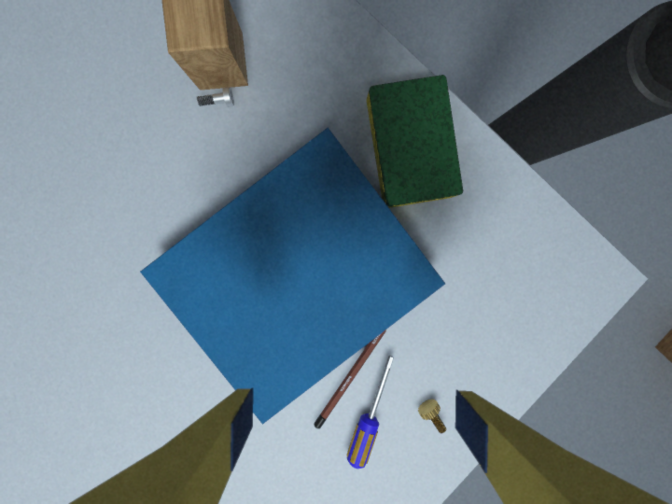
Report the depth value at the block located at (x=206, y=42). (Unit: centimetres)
Its depth is about 23.3 cm.
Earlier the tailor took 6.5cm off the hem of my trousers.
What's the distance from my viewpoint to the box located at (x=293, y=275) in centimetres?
The box located at (x=293, y=275) sits about 25.7 cm away.
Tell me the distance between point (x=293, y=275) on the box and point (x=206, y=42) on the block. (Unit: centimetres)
Looks like 17.3 cm.
